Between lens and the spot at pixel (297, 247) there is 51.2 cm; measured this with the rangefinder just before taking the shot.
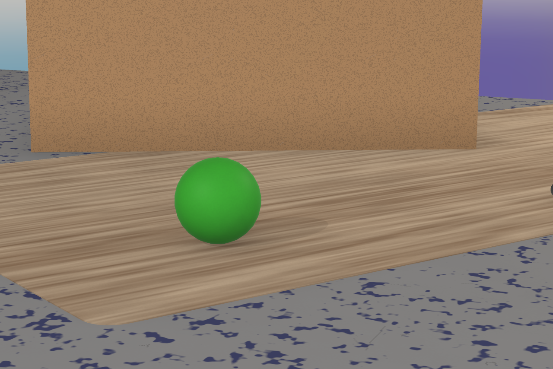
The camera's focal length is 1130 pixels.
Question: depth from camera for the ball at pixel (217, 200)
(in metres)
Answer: 0.495 m

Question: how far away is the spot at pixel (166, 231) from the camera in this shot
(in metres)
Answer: 0.54 m

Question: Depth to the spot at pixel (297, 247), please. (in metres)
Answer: 0.512 m

